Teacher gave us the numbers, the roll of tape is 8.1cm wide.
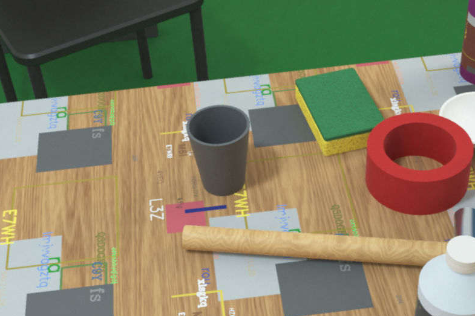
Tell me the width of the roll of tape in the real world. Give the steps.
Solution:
Physical size ≈ 8.1 cm, as given
So the width is 8.1 cm.
